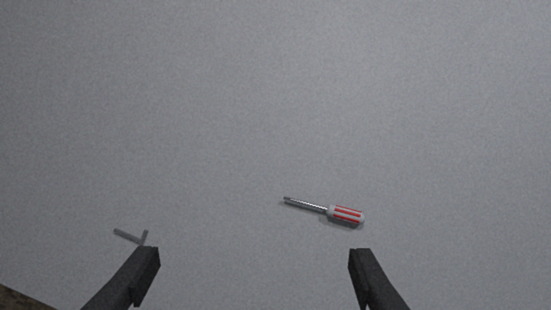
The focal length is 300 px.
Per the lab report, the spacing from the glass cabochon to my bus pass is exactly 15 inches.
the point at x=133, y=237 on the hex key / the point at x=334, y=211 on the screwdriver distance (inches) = 12.7
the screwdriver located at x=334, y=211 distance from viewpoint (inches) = 16.1
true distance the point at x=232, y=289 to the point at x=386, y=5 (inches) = 19
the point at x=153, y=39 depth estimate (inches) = 22
